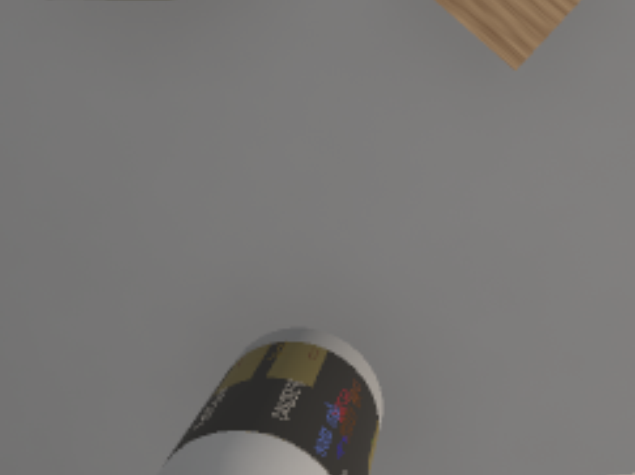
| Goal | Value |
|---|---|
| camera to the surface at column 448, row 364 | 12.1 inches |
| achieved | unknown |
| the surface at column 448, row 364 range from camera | 13 inches |
